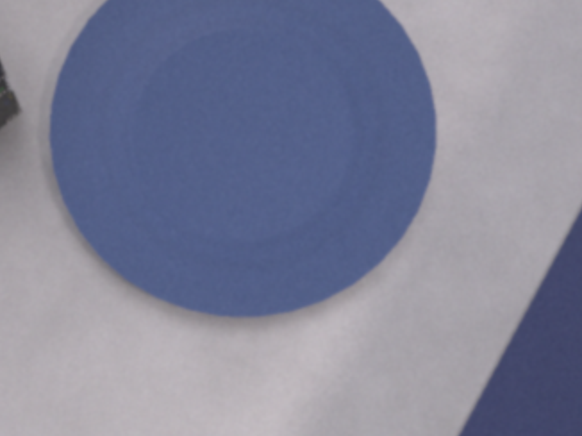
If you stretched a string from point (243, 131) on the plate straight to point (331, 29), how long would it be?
8.9 centimeters
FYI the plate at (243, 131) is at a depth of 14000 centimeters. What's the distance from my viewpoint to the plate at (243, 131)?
It looks closer to 95.5 centimeters, so I'd double-check that 14000 centimeters.
